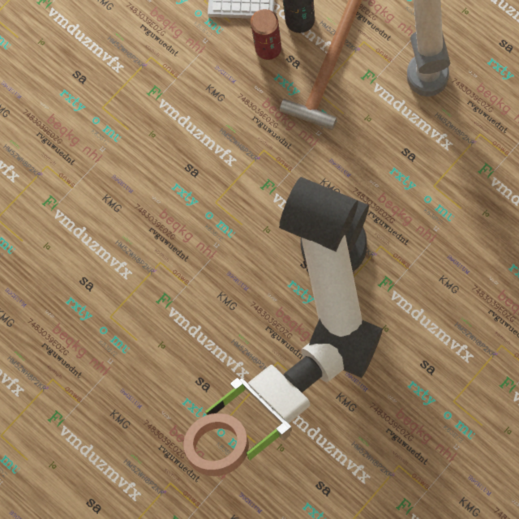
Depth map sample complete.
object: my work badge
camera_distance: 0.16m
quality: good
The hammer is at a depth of 3.19m.
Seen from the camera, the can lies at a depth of 3.1m.
